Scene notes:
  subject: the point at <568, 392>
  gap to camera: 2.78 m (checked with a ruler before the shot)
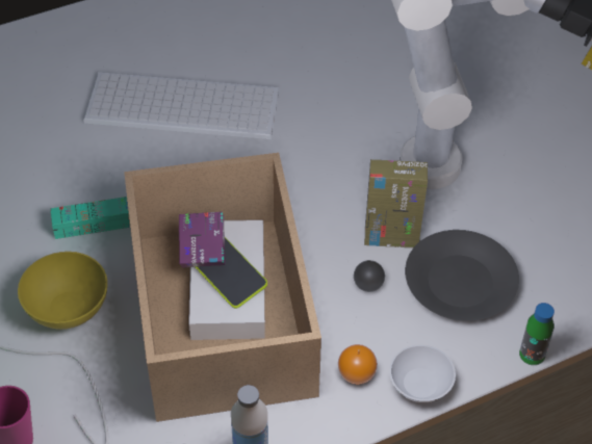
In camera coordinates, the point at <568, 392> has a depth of 2.78 m.
